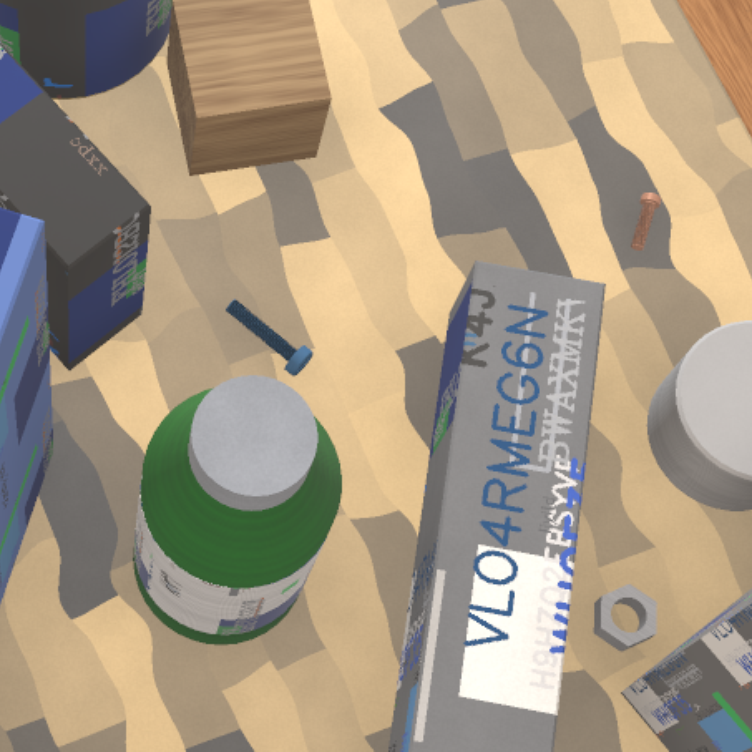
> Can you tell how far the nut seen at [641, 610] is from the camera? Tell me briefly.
The camera sees the nut seen at [641, 610] at a depth of 22.6 in.
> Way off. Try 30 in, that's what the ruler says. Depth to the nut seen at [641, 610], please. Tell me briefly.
The nut seen at [641, 610] has a depth from the camera of 30 in.
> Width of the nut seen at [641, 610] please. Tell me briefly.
In reality, the nut seen at [641, 610] is 1 in wide.
